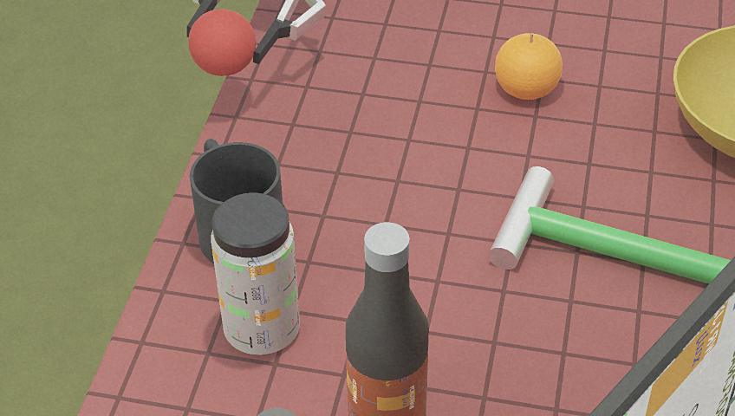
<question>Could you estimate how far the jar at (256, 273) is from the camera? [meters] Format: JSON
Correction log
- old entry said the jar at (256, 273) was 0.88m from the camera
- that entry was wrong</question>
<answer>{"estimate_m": 1.032}</answer>
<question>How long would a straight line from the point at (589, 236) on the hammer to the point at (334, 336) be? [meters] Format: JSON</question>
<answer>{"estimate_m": 0.244}</answer>
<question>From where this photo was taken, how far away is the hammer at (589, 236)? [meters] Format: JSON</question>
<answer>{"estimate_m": 1.172}</answer>
